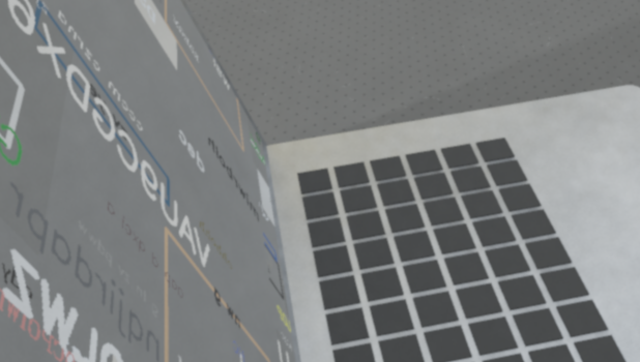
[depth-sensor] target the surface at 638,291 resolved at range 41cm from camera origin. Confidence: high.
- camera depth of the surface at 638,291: 41cm
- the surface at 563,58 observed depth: 61.4cm
